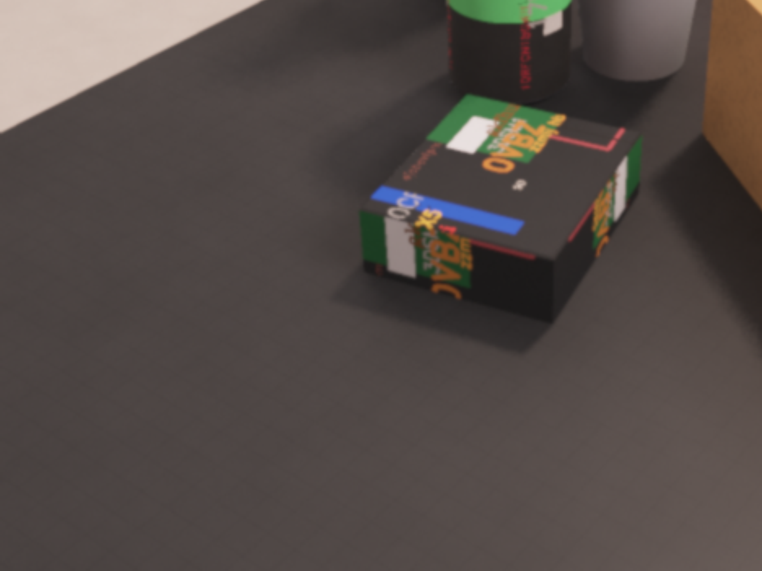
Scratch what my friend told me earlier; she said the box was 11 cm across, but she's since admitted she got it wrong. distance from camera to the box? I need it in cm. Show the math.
Actual size: about 8.2 cm
Opposite edges: (394, 173), (611, 232)
Size in pixels = sqrt((611 - 394)^2 + (232 - 173)^2) = 225 px
Focal length: about 1430 px
Depth = focal length * actual size / size in pixels = 1430 * 8.2 / 225 = 52.1 cm
